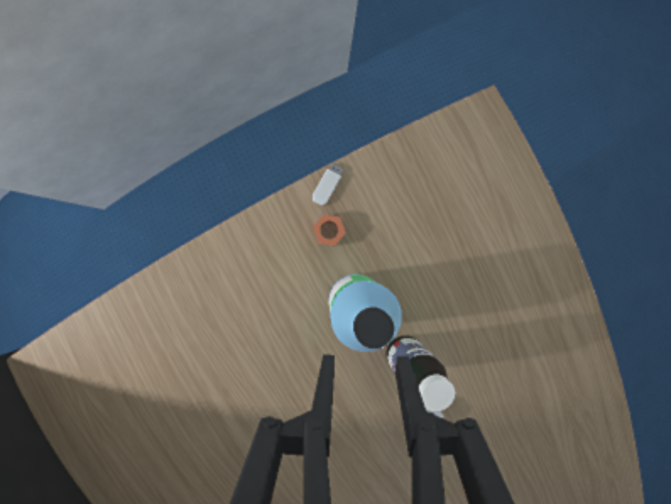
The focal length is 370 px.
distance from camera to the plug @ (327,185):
42.1 centimeters.
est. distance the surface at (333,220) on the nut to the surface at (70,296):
108 centimeters.
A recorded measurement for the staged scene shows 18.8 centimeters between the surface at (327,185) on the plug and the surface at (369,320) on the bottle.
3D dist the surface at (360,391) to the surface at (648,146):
142.1 centimeters.
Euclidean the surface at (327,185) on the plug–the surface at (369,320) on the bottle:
18.8 centimeters.
